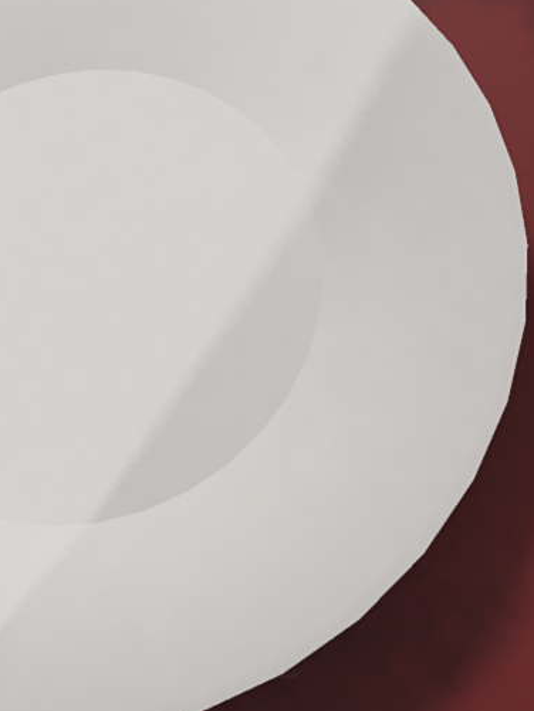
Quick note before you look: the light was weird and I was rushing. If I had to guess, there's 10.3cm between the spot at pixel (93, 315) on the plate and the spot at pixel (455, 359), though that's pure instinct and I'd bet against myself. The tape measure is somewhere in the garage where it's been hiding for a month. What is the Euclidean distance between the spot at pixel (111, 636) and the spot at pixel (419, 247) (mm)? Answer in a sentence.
The distance is about 93 millimetres.
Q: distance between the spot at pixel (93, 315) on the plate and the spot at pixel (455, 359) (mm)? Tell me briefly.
Approximately 74 millimetres.
